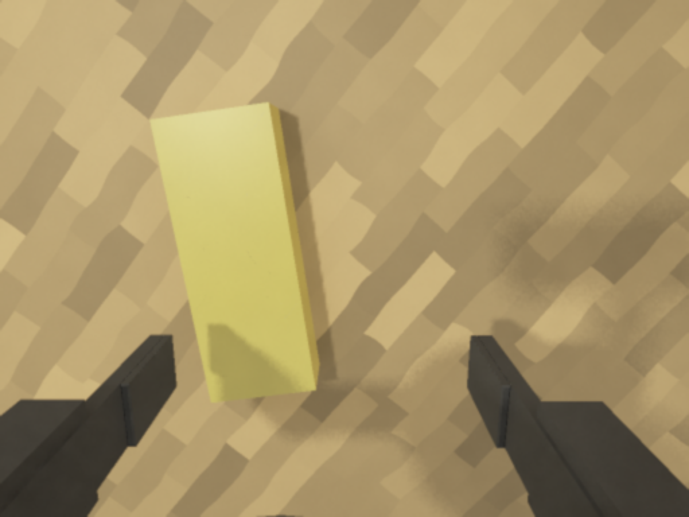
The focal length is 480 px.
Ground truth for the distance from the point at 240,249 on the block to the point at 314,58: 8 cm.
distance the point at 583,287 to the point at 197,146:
17 cm
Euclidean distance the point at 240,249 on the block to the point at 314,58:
8 cm
